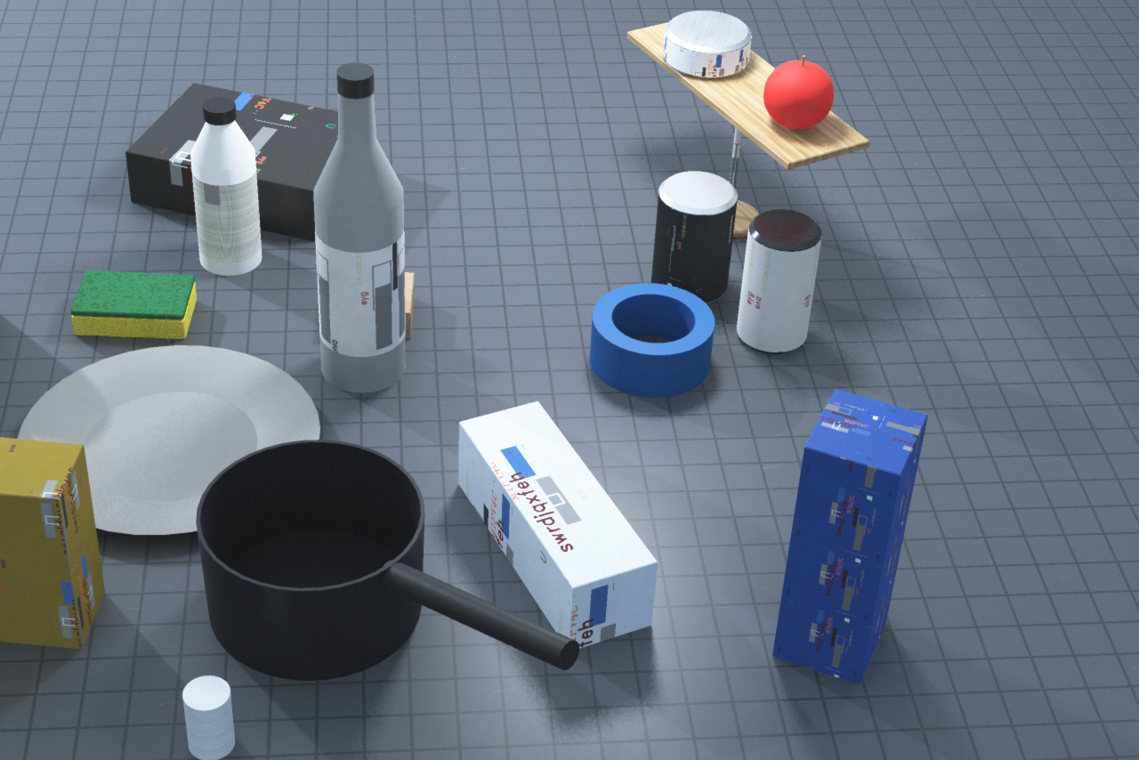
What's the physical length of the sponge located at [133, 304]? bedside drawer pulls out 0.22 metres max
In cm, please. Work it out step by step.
Depth: about 174.2 cm
Edge pixels: (74, 302), (193, 307)
Span in pixels = sqrt((193 - 74)^2 + (307 - 302)^2) = 119 px
Focal length: about 1910 px
Actual span = depth * span in pixels / focal length = 174.2 * 119 / 1910 = 10.9 cm
